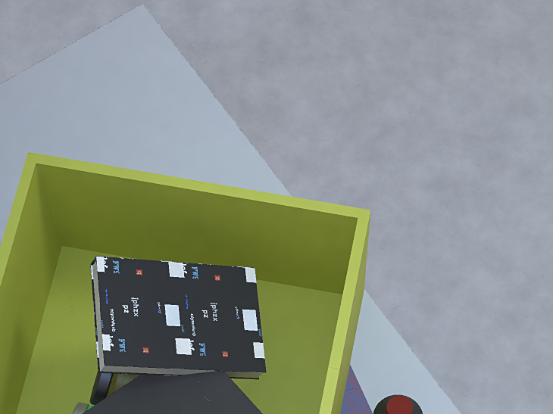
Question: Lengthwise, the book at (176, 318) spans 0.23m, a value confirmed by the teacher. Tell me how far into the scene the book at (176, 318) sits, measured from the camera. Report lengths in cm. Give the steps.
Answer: Actual span ≈ 23.0 cm (as stated)
Edge pixels: (94, 314), (260, 321)
Apparent span = √((260 - 94)² + (321 - 314)²) = 166 px
Focal length ≈ 1620 px
Distance = focal length · actual span / apparent span = 1620 · 23.0 / 166 = 224.5 cm
